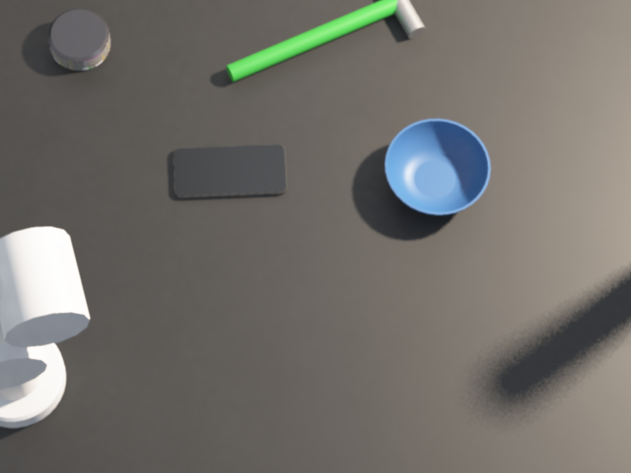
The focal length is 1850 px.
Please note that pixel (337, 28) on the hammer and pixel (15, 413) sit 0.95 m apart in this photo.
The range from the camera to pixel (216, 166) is 3.4 m.
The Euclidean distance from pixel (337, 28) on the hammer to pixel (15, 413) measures 0.95 m.
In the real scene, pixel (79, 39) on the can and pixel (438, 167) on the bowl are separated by 0.71 m, point to point.
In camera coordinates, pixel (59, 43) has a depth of 3.44 m.
